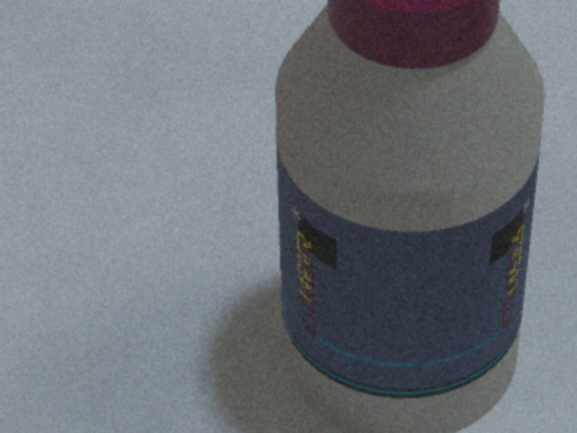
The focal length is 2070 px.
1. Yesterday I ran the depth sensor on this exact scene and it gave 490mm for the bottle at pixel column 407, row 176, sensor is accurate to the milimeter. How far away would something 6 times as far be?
2940mm
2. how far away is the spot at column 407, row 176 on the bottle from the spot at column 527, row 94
38mm
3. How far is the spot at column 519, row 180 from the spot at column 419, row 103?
40mm
